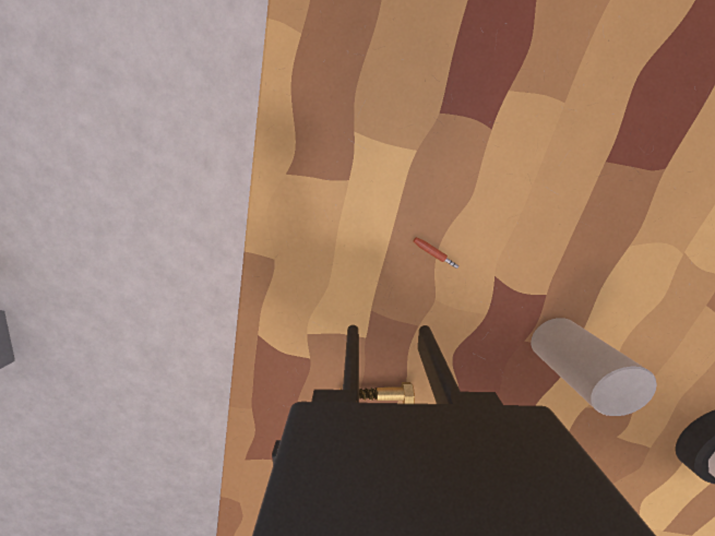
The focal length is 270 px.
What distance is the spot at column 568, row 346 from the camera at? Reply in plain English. Looks like 21.8 centimetres.
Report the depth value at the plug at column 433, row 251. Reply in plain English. About 21.8 centimetres.
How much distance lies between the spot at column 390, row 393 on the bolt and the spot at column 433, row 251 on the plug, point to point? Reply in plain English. Looks like 13.9 centimetres.
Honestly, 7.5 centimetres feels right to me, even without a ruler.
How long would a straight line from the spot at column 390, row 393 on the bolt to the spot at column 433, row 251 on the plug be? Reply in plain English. It comes to 13.9 centimetres.
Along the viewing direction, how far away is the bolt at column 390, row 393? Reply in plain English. It's 25.4 centimetres away.
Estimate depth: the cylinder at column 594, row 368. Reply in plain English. The camera is 19.5 centimetres from the cylinder at column 594, row 368.
